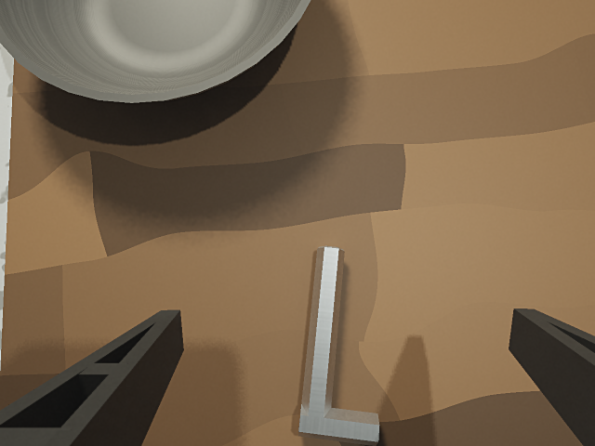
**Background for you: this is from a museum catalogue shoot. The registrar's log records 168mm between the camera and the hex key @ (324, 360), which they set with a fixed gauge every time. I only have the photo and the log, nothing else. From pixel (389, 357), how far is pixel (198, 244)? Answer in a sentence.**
The distance from pixel (389, 357) to pixel (198, 244) is 101mm.

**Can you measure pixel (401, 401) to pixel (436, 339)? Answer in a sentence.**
The distance from pixel (401, 401) to pixel (436, 339) is 31mm.

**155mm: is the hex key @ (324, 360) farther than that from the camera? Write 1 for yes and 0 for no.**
1

